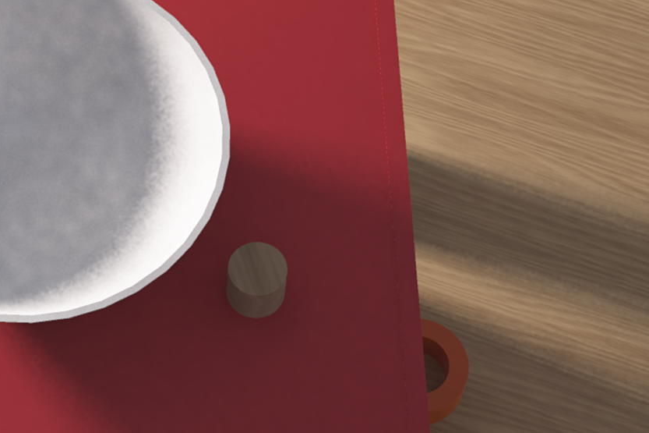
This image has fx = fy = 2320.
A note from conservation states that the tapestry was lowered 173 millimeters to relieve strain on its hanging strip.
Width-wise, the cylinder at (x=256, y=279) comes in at 22 millimeters.
